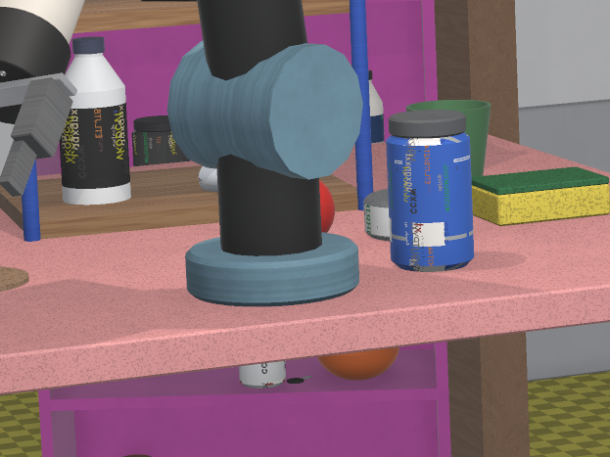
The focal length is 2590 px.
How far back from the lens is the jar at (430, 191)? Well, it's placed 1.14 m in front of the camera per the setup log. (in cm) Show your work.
Depth ≈ 114.0 cm (your figure)
There's nothing to calculate: the depth is 114.0 cm.
